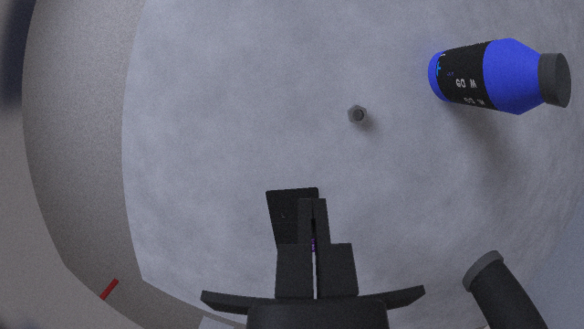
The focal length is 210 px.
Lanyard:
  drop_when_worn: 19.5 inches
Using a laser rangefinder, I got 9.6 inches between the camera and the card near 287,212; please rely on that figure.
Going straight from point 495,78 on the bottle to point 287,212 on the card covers 9.5 inches.
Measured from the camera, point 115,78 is 44.9 inches away.
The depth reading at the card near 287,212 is 9.6 inches.
